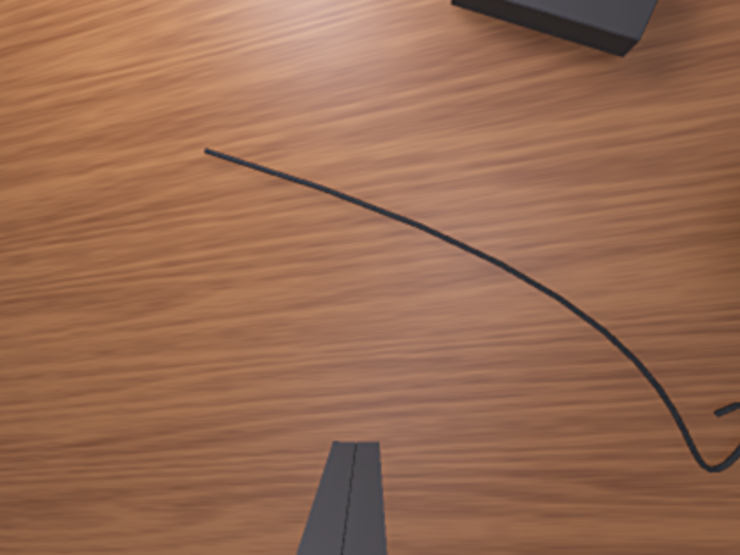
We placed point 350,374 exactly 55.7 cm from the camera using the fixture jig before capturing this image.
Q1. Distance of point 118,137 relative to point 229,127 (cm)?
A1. Straight line: 16.6 centimeters.

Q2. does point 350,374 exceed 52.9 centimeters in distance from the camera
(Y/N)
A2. Y

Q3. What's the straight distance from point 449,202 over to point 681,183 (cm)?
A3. 25.2 centimeters

